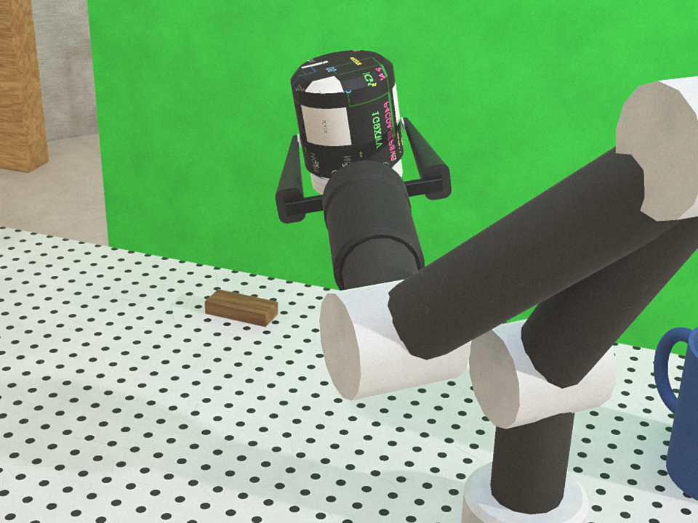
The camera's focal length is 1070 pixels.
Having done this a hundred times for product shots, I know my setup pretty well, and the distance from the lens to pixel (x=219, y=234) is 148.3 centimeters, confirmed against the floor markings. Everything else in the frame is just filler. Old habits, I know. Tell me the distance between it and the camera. 148.3 centimeters
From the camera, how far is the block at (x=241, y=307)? 103.1 centimeters
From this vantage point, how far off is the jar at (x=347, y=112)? 90.6 centimeters
